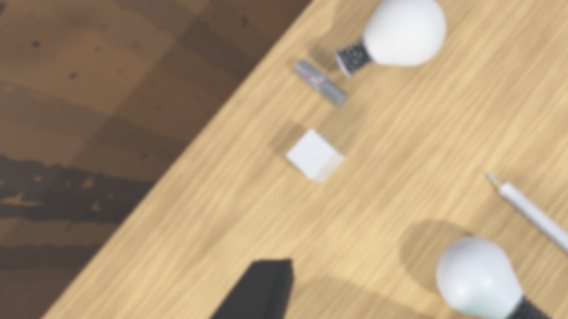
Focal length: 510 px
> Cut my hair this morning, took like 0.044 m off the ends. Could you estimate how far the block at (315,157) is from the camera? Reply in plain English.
The distance from the camera to the block at (315,157) is 0.393 m.
